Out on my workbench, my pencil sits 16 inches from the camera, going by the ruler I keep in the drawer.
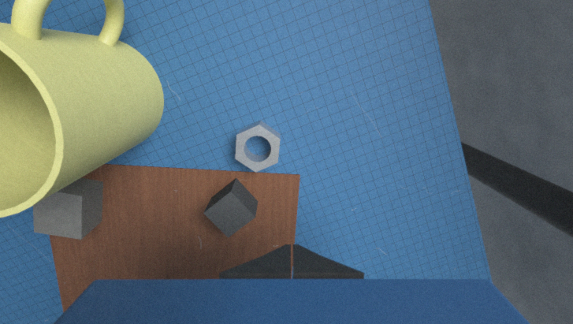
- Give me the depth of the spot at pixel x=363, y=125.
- It's 9.4 inches away.
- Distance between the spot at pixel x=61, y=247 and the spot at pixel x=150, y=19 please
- Around 8.1 inches.
